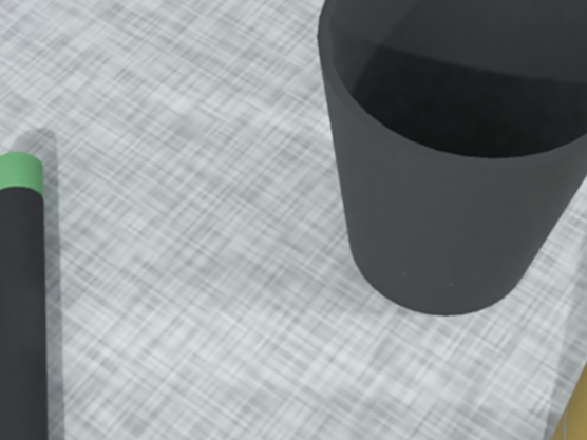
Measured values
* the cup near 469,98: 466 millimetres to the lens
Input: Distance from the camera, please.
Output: 466 millimetres
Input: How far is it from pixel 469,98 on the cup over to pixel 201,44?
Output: 136 millimetres
